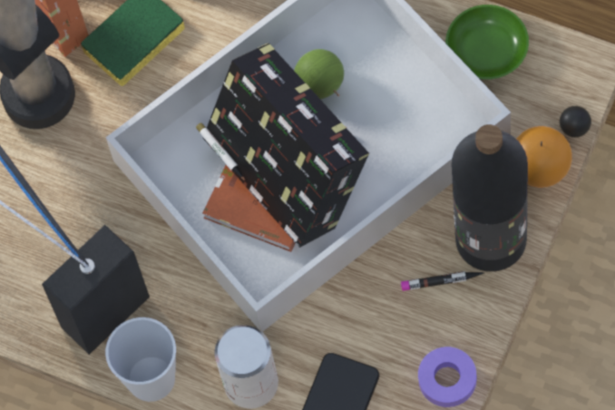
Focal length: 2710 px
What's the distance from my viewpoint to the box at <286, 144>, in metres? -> The box at <286, 144> has a depth from the camera of 3.26 metres.
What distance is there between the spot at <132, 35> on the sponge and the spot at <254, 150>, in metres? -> In the real scene, the spot at <132, 35> on the sponge and the spot at <254, 150> are separated by 0.26 metres, point to point.
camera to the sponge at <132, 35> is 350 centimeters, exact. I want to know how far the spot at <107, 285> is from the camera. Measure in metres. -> The spot at <107, 285> has a depth from the camera of 3.25 metres.
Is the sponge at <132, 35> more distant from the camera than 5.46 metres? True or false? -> false
